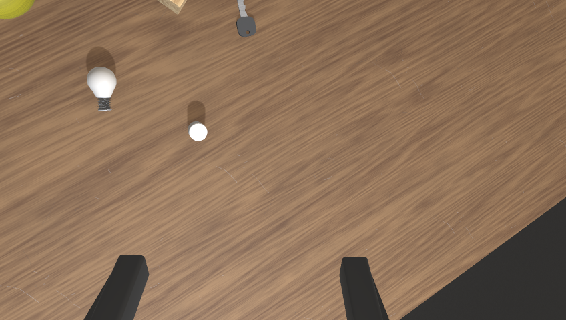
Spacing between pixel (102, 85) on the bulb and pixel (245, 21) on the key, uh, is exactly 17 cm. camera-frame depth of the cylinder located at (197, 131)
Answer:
The camera is 40.8 cm from the cylinder located at (197, 131).
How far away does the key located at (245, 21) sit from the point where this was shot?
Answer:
The camera is 42.3 cm from the key located at (245, 21).
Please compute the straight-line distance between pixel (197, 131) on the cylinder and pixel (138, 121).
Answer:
Straight line: 6.7 cm.
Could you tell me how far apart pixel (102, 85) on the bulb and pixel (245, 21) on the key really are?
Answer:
17 cm
